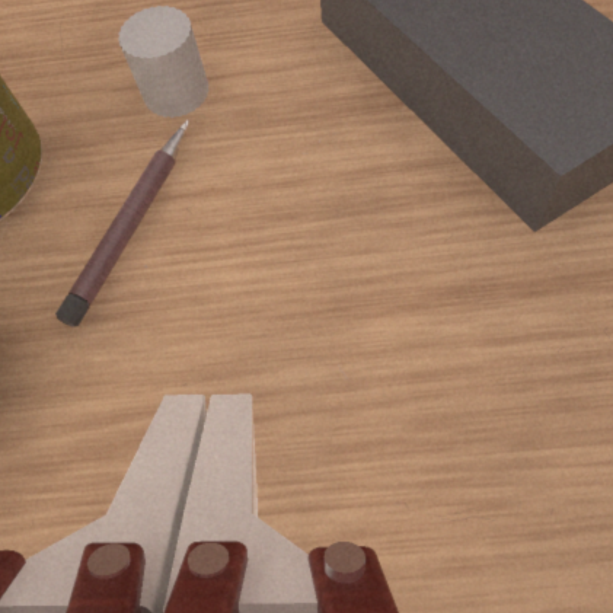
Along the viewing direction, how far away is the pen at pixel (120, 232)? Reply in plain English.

The range from the camera to the pen at pixel (120, 232) is 20.8 centimeters.

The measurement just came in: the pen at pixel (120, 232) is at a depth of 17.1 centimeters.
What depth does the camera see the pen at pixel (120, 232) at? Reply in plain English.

Measured from the camera, the pen at pixel (120, 232) is 17.1 centimeters away.

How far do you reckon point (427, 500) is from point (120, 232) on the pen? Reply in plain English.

The direct distance between point (120, 232) on the pen and point (427, 500) works out to 10.7 centimeters.

